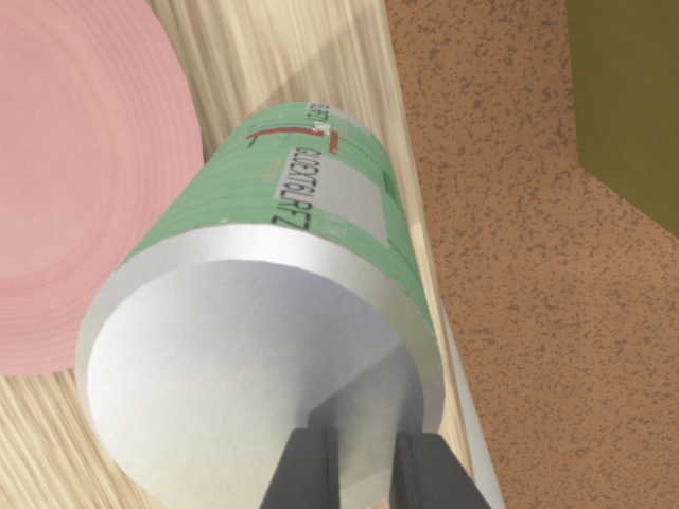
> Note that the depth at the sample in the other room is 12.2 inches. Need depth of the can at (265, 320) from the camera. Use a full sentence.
The distance from the camera to the can at (265, 320) is 3.6 inches.
